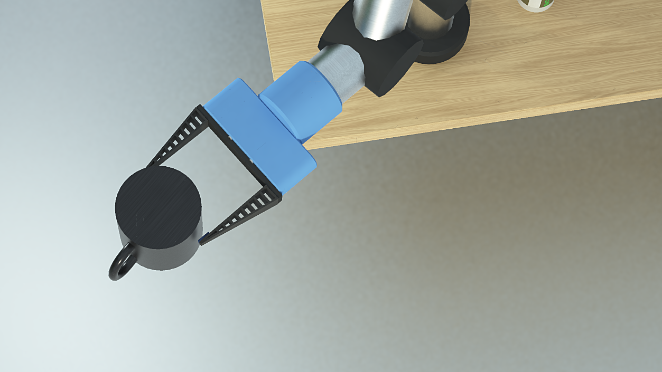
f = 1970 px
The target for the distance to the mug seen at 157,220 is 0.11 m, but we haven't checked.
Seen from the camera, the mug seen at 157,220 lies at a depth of 2.01 m.
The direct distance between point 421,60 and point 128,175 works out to 0.84 m.
